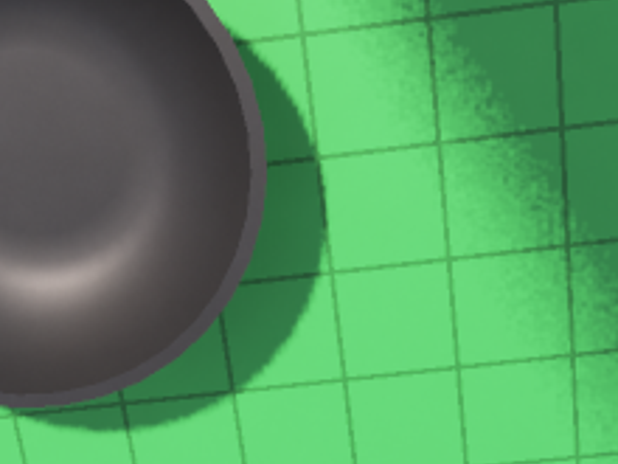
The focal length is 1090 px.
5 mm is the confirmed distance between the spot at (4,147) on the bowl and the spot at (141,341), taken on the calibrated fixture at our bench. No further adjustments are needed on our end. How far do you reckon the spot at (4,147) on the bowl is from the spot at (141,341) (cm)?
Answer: It looks closer to 5 centimetres, so I'd double-check that 5 mm.
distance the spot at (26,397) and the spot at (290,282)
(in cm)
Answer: ~6.1 centimetres
